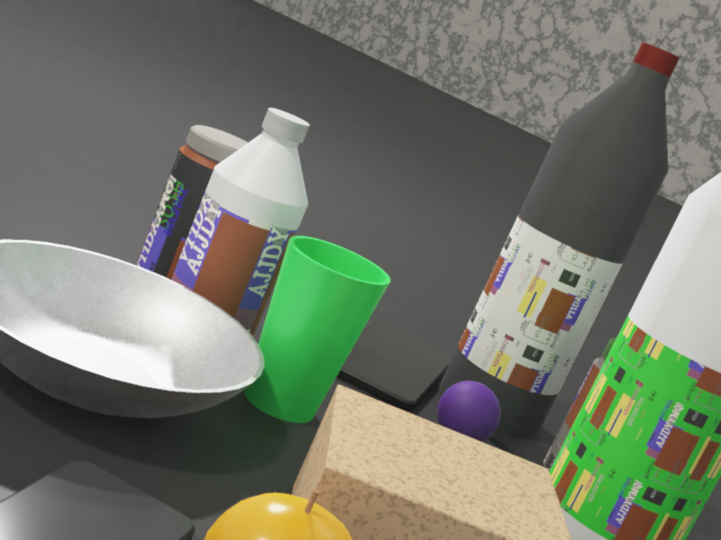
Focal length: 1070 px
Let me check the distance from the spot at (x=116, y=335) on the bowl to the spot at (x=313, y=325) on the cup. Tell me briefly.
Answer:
I get 129 millimetres.
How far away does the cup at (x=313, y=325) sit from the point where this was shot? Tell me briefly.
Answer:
Depth: 663 millimetres.
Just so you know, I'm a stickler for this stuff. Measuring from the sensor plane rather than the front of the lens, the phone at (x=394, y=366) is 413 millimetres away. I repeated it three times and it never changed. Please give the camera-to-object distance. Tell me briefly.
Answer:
413 millimetres.
